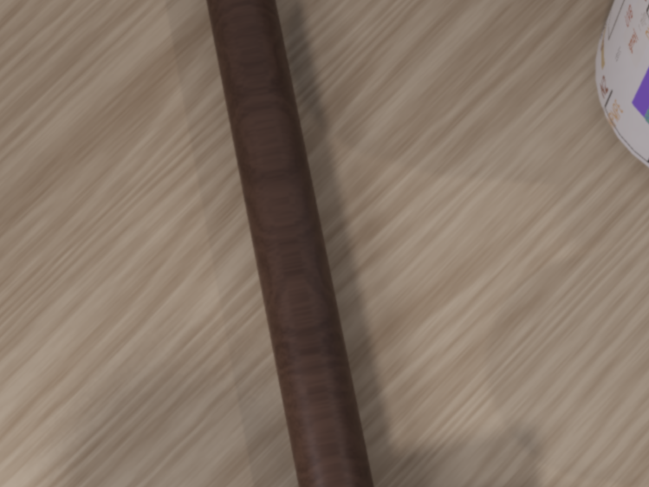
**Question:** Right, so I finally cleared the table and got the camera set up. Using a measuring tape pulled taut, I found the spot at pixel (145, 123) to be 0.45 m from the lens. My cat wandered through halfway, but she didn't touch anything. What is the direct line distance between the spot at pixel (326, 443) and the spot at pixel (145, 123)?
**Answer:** Going straight from the spot at pixel (326, 443) to the spot at pixel (145, 123) covers 0.109 m.

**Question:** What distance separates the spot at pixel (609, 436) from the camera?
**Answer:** The depth of the spot at pixel (609, 436) is 0.424 m.

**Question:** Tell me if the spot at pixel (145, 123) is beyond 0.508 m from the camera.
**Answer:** no

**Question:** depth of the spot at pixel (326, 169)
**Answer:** The distance from the camera to the spot at pixel (326, 169) is 0.445 m.

